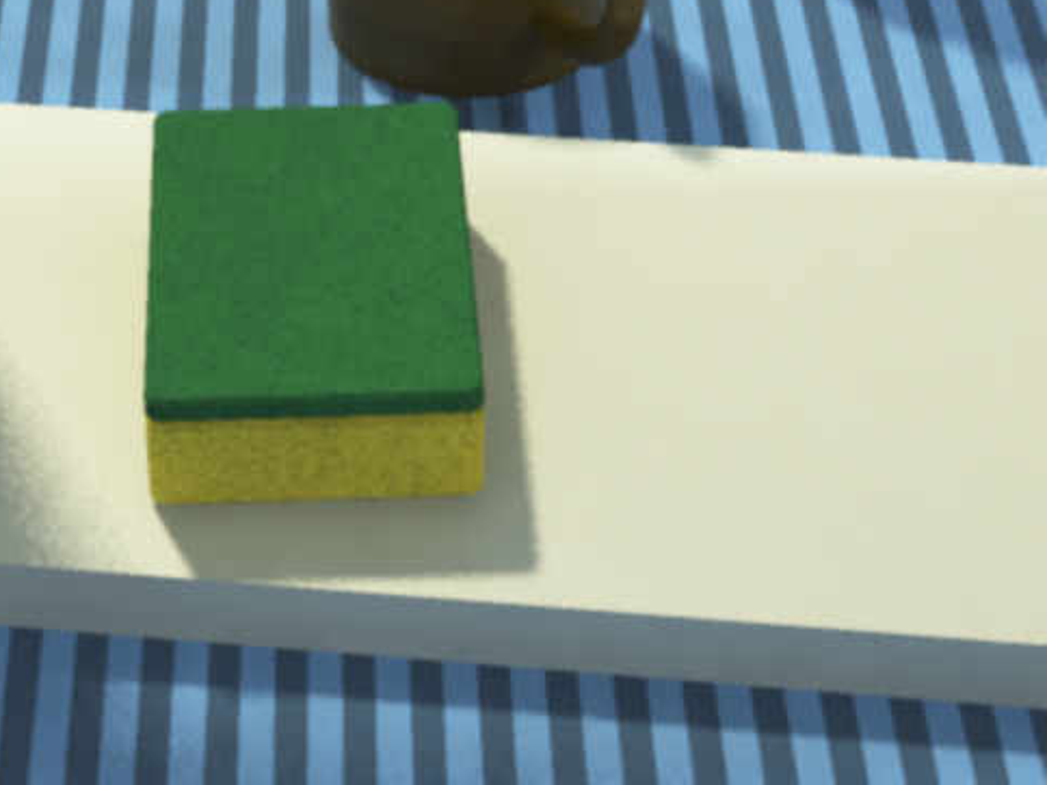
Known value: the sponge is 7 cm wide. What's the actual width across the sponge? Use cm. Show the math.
Physical span = 7.0 cm (your figure)
So the width is 7.0 cm.
